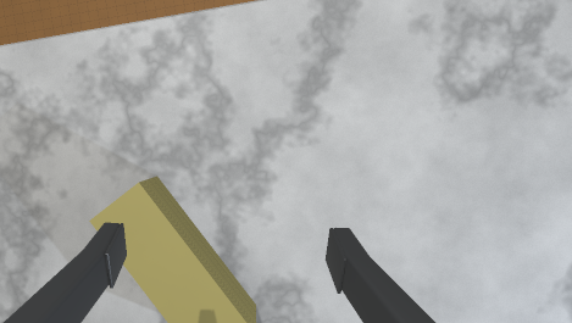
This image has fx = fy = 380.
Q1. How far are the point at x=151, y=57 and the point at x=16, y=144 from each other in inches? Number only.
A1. 5.5

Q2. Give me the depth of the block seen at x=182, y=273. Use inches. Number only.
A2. 10.2

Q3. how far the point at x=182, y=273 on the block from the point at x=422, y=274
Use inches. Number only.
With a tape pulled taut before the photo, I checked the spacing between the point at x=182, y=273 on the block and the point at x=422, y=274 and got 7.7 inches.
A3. 7.7

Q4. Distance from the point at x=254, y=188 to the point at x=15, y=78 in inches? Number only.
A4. 8.8

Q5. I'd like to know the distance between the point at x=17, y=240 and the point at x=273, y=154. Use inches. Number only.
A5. 9.2

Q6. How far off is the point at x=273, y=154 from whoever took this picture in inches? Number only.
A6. 12.3

